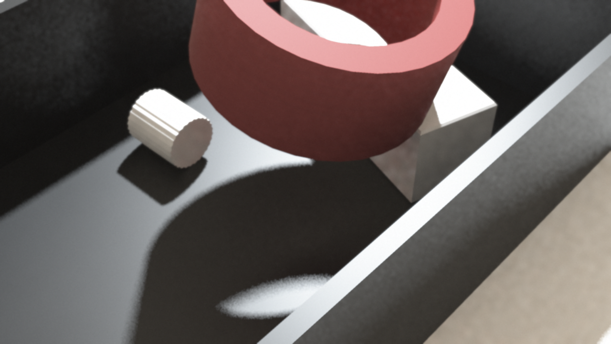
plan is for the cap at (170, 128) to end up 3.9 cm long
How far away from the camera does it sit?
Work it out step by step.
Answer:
True size ~ 3.7 cm
Opposite edges: (134, 104), (205, 151)
Size in the image = sqrt((205 - 134)**2 + (151 - 104)**2) = 85 px
Focal length ~ 880 px
Distance = focal length * true size / size in the image = 880 * 3.7 / 85 = 38.3 cm
